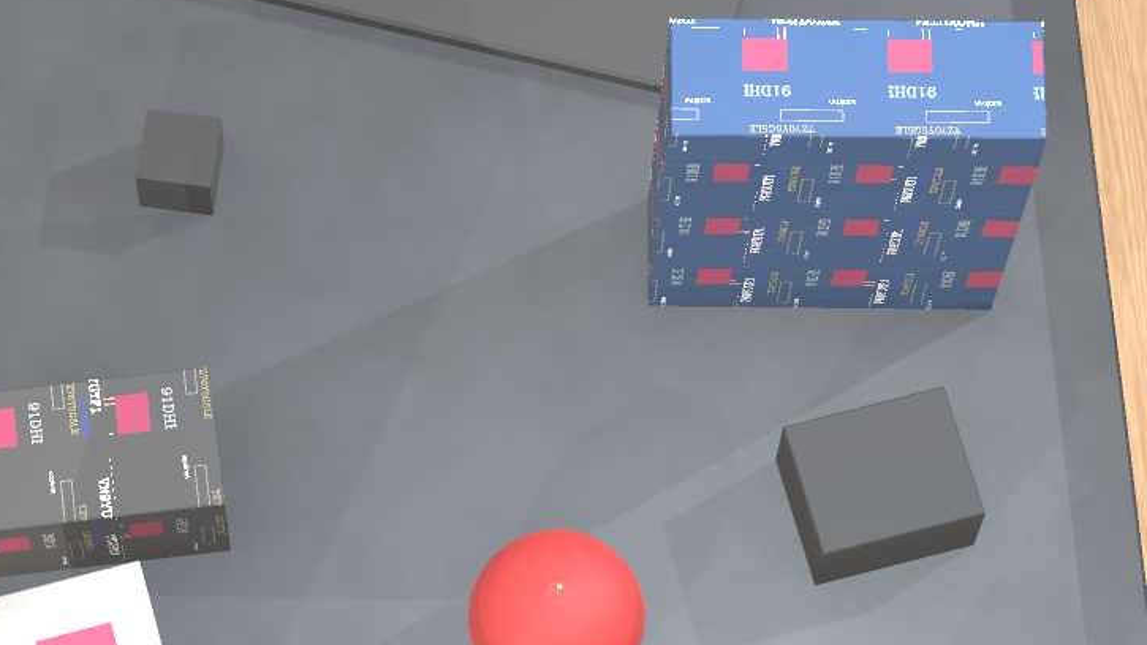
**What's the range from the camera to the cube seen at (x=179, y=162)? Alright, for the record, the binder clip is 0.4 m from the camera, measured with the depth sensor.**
~2.2 m

